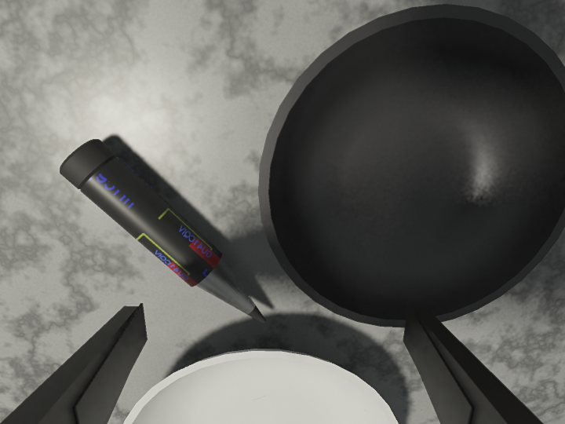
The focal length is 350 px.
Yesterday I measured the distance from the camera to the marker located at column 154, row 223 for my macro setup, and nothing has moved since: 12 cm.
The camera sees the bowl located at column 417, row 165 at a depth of 12.9 cm.
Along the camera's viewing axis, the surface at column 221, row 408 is 16.3 cm out.
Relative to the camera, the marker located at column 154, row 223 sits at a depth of 12 cm.
